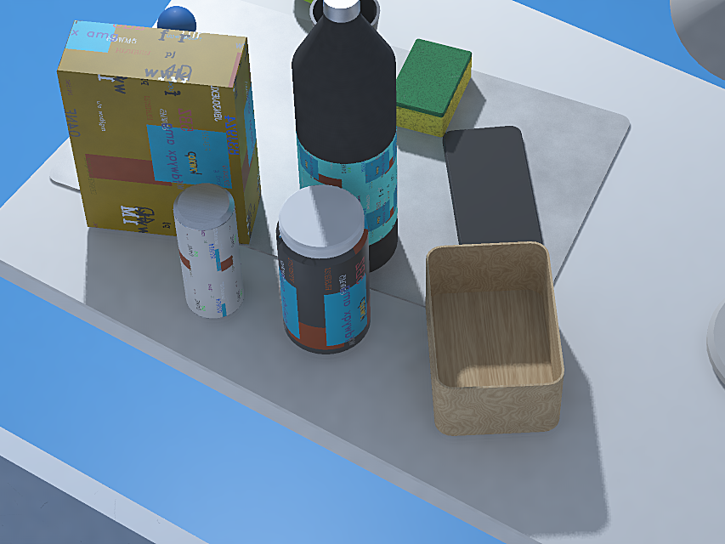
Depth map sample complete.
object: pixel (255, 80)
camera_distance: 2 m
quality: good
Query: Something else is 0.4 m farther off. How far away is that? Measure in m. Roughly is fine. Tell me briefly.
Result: That would be 2.4 m.
